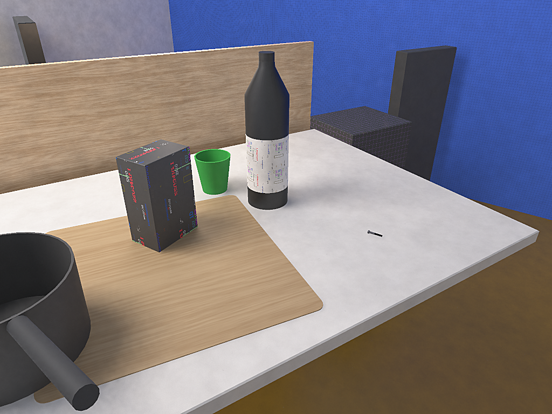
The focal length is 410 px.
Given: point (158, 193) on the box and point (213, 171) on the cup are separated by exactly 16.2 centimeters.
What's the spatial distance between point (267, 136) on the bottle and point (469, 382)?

97.1 centimeters

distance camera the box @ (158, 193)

51.1 centimeters

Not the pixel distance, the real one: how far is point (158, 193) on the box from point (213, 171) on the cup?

16.2 centimeters

